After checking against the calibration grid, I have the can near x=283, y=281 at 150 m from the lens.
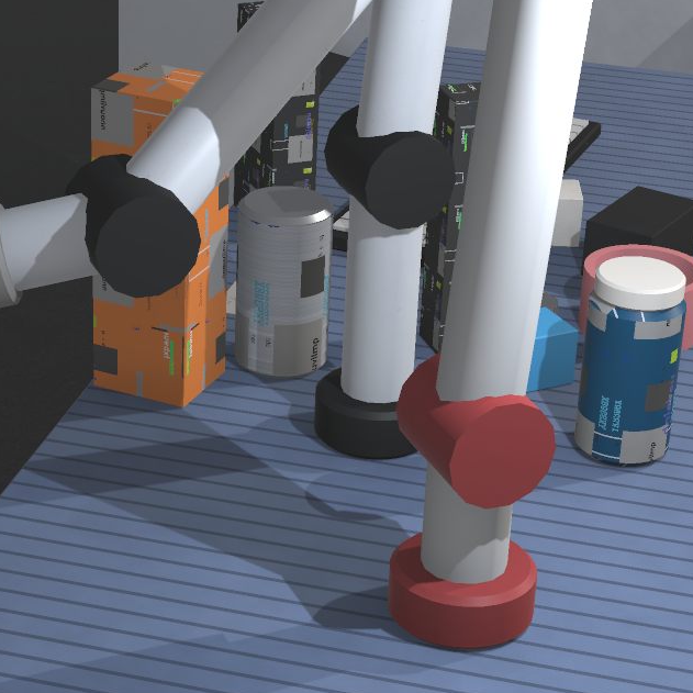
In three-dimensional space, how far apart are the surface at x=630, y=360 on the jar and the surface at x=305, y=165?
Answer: Around 42.5 centimetres.
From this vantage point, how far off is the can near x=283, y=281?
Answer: Roughly 147 centimetres. The 150 m figure must have the wrong number or unit.
